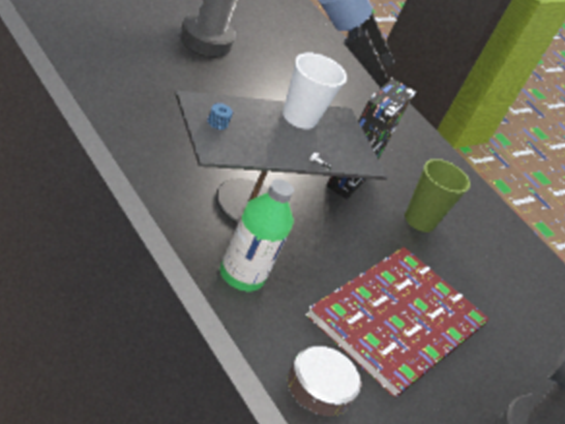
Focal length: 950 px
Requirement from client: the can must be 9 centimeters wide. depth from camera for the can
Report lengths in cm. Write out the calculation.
Actual size ≈ 8.0 cm
Endpoints: (295, 362), (351, 400)
Apparent size = √((351 − 295)² + (400 − 362)²) = 68 px
Distance from the camera = focal length × actual size ÷ apparent size = 950 × 8.0 ÷ 68 = 111.8 cm
